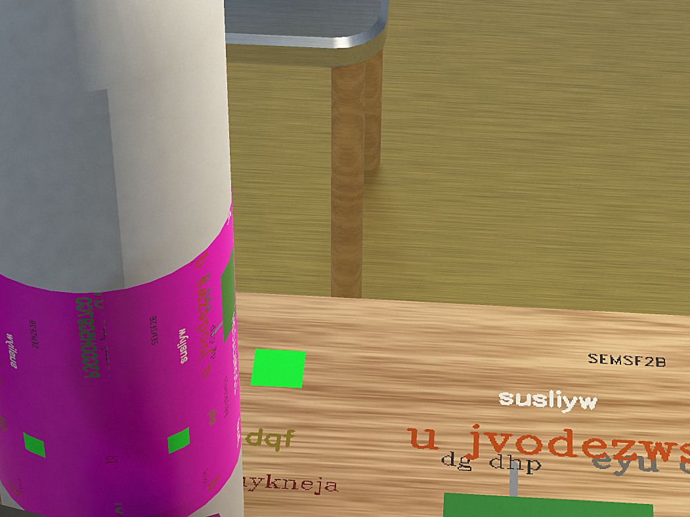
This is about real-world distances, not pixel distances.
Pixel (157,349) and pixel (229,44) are 1.03 m apart.
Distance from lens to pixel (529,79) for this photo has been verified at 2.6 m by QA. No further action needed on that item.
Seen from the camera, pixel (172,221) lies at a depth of 0.69 m.
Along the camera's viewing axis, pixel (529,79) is 2.6 m out.
